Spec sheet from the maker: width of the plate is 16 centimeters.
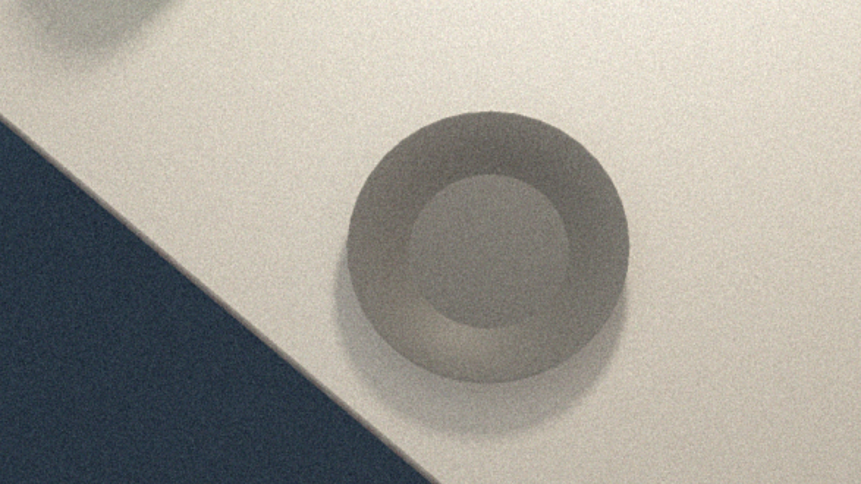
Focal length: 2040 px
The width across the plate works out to 16 centimeters.
